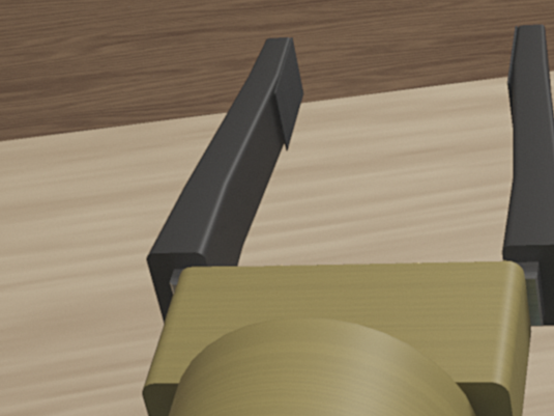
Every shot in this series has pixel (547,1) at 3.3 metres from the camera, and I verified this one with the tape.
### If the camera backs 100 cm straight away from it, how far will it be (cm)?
430

